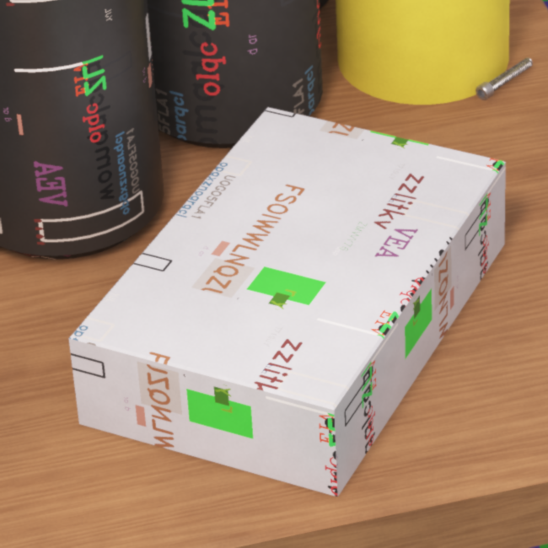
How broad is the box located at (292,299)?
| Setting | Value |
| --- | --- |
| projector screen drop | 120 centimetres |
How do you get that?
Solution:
Depth ≈ 77.9 cm
Endpoints: (174, 215), (418, 375)
Size in the image = sqrt((418 - 174)^2 + (375 - 215)^2) = 292 px
Focal length ≈ 2400 px
Real size = depth * size in the image / focal length = 77.9 * 292 / 2400 = 9.5 cm
